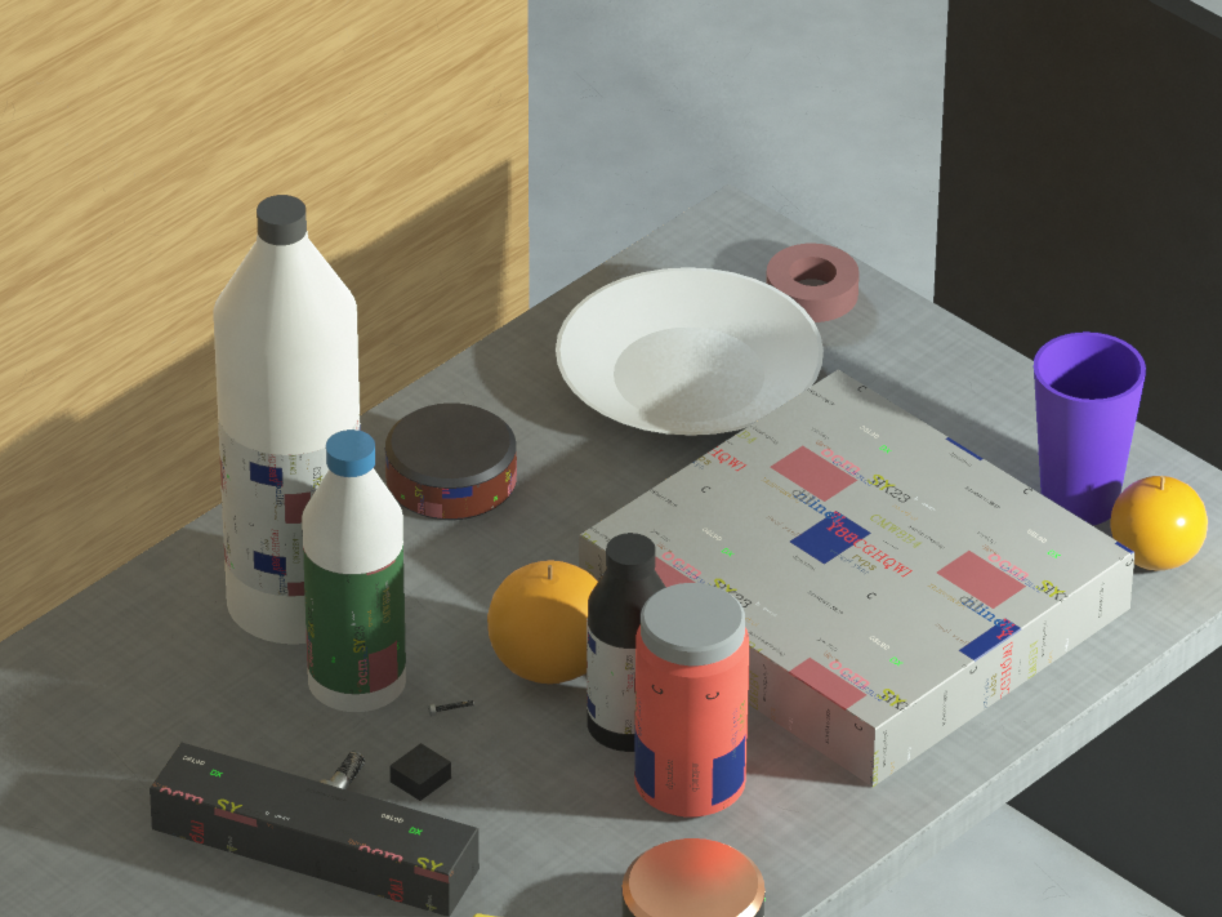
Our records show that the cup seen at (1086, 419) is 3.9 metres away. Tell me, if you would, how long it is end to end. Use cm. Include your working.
Depth ≈ 390.0 cm (as stated)
Endpoints: (1061, 506), (1096, 333)
Size in the image = √((1096 − 1061)² + (506 − 333)²) = 177 px
Focal length ≈ 6160 px
Real size = depth × size in the image / focal length = 390.0 × 177 / 6160 = 11.2 cm
